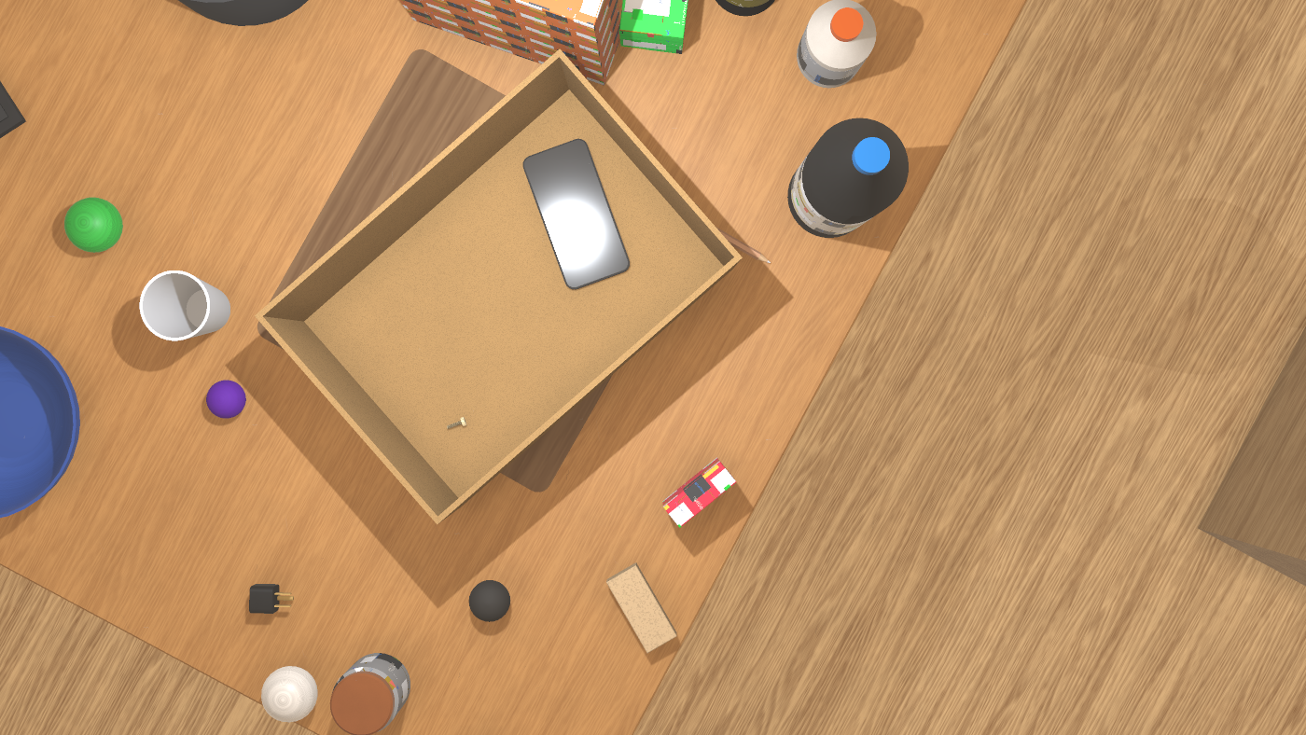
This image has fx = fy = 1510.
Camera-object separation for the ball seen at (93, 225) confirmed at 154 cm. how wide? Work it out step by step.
Distance ≈ 154.0 cm (from the question)
Edges: (68, 237), (119, 212)
Apparent span = √((119 - 68)² + (237 - 212)²) = 57 px
Actual span = distance × apparent span / focal length = 154.0 × 57 / 1510 = 5.8 cm
